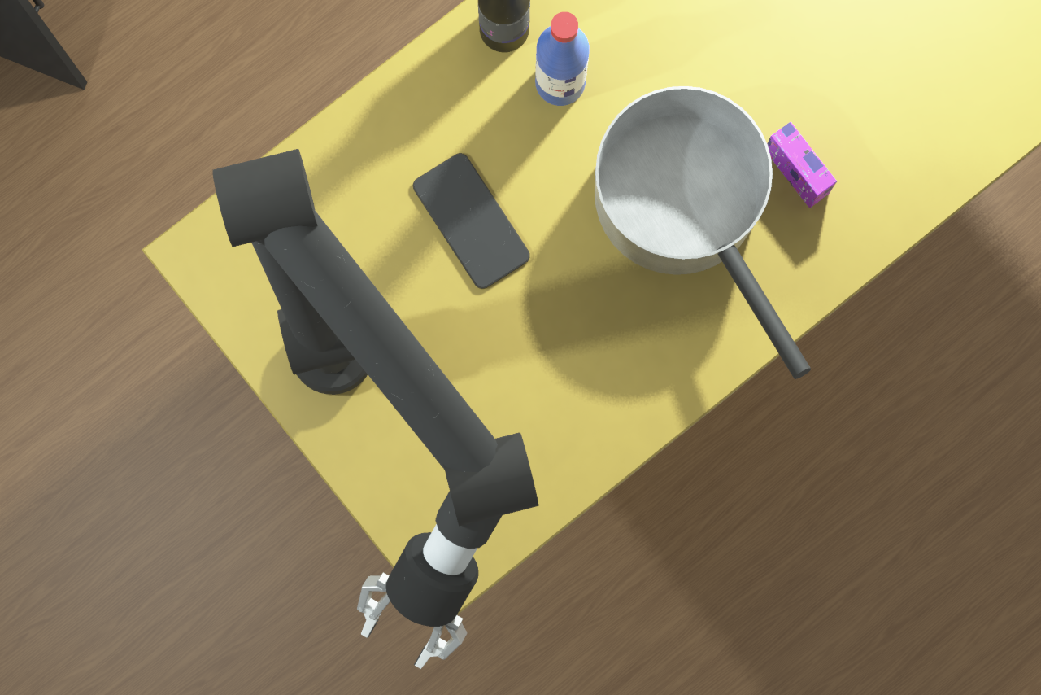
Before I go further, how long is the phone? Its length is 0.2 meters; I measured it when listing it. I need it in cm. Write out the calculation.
Actual size = 20.0 cm (given)
There's nothing to calculate: the length is 20.0 cm.
